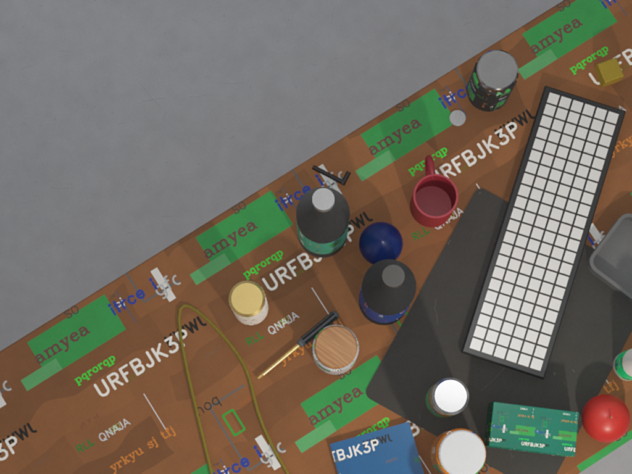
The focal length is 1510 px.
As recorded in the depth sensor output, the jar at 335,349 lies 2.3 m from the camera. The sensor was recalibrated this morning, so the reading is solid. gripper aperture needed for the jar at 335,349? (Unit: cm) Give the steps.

Depth = 230.0 cm (as stated)
Edges: (312, 349), (358, 349)
Size in pixels = 358 - 312 = 46 px
Real size = depth × size in pixels / focal length = 230.0 × 46 / 1510 = 7.0 cm
